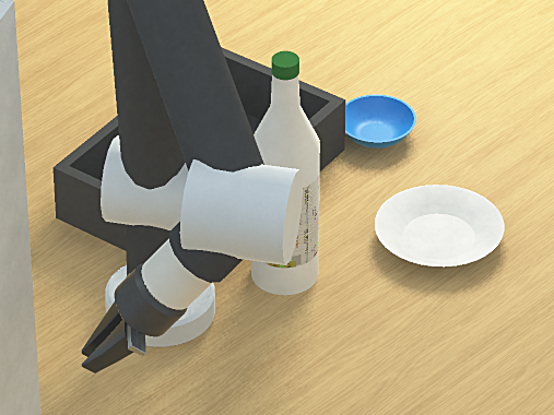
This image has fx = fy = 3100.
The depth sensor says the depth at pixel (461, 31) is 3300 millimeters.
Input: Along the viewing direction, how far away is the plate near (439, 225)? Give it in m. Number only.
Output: 3.04
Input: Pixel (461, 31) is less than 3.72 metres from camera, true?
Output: Yes
